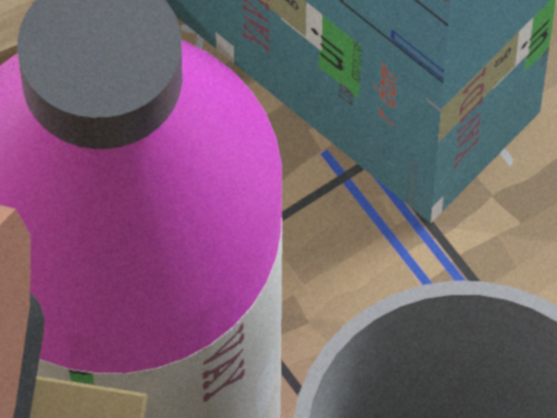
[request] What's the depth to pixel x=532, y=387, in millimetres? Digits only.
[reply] 798
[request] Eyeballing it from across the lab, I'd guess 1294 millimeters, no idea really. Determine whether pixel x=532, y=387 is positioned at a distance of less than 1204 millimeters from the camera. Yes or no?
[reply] yes
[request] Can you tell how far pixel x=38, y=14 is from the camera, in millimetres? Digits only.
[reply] 707
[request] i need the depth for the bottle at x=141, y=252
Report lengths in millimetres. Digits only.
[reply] 730
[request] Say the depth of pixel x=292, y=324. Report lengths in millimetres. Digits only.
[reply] 883
